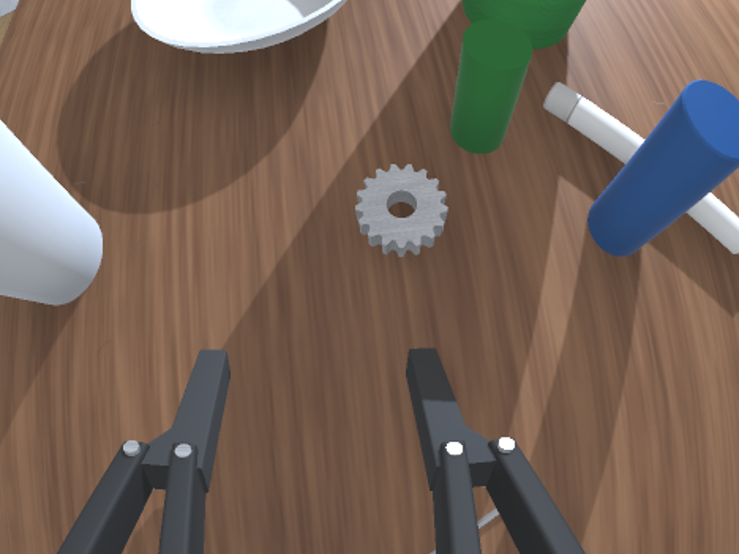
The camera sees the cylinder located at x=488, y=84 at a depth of 15.8 cm.
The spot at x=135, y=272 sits 19.7 cm from the camera.
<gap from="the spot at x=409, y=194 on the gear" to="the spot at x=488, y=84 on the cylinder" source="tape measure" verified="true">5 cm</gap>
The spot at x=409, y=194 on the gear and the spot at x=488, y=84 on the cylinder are 5 cm apart.
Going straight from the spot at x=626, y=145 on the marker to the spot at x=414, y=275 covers 10.3 cm.
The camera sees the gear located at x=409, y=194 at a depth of 17.4 cm.
